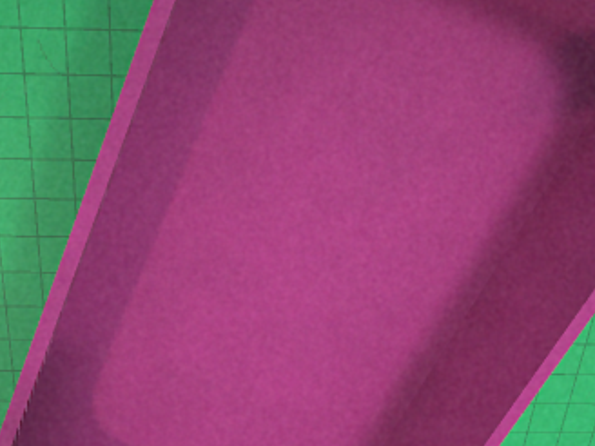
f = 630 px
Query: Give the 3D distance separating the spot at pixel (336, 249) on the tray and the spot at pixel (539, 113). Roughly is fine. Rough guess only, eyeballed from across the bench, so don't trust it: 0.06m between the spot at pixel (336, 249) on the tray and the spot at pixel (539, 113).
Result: I'd say 0.07m.
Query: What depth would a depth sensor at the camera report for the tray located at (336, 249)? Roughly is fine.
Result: About 0.2m.
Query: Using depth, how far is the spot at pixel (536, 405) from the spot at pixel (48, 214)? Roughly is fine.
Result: roughly 0.19m
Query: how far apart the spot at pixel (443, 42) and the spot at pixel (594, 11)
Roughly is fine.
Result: About 0.04m.
